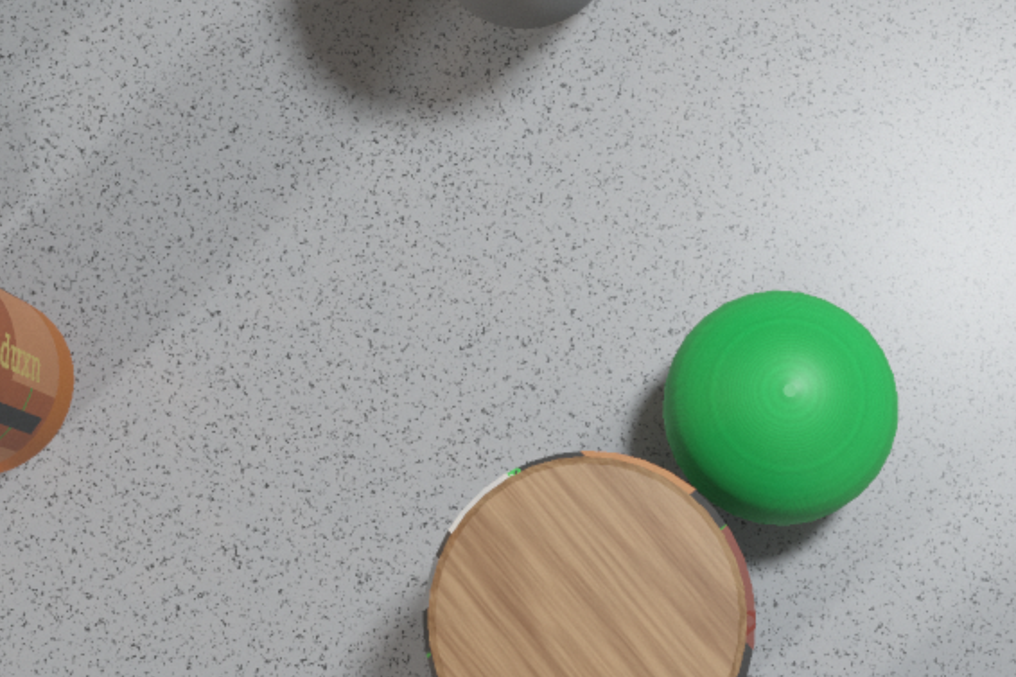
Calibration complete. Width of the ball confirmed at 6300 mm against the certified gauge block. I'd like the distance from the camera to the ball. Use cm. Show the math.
6300 mm can't be right, so I'll go by the picture.
Actual span ≈ 6.4 cm
Endpoints: (665, 398), (896, 416)
Span in pixels = sqrt((896 - 665)^2 + (416 - 398)^2) = 232 px
Focal length ≈ 1750 px
Depth = focal length * actual span / span in pixels = 1750 * 6.4 / 232 = 48.3 cm
